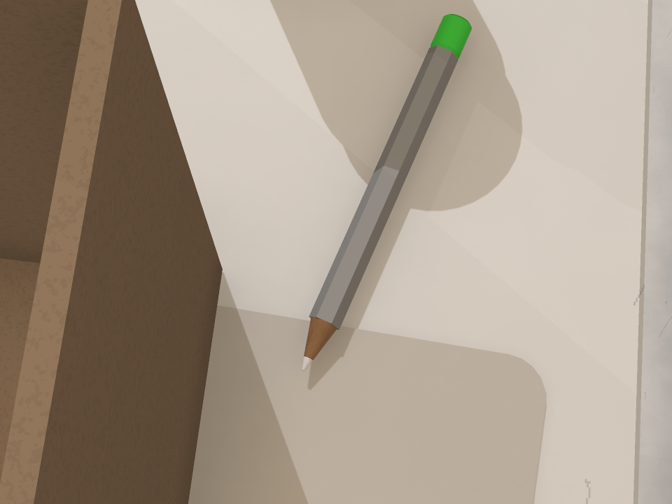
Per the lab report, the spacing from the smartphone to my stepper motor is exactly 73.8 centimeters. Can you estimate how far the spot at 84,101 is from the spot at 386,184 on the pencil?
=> 22.5 centimeters
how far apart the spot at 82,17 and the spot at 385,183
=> 21.4 centimeters
